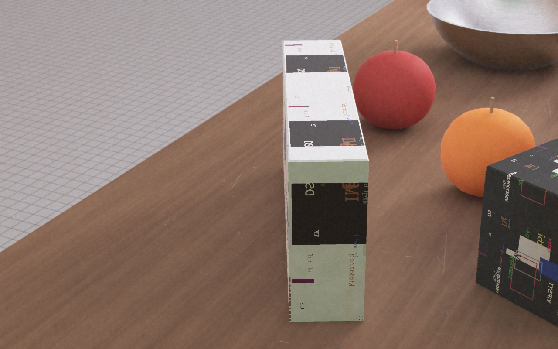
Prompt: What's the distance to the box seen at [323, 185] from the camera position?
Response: Around 465 millimetres

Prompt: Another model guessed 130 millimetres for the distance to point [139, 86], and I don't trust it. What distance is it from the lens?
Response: Around 2713 millimetres

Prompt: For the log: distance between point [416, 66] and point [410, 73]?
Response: Around 8 millimetres

